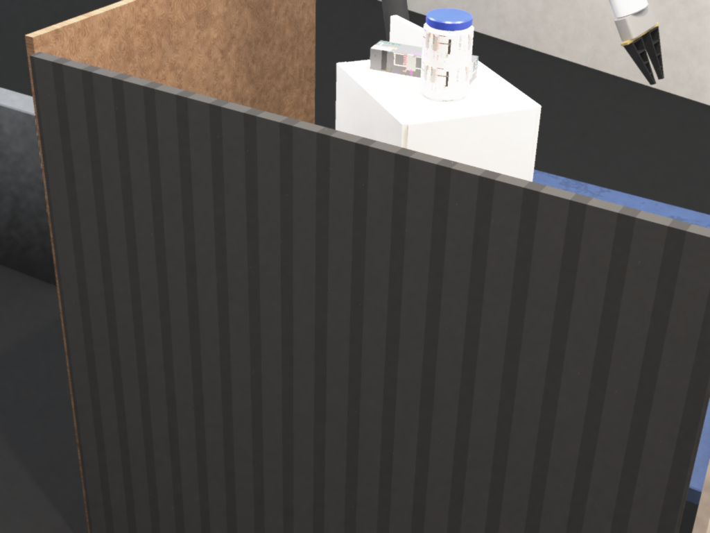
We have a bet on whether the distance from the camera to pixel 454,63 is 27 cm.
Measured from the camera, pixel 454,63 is 178 cm away.
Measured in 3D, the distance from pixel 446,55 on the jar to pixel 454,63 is 2 cm.
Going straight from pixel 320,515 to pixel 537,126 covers 72 cm.
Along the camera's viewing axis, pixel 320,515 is 172 cm out.
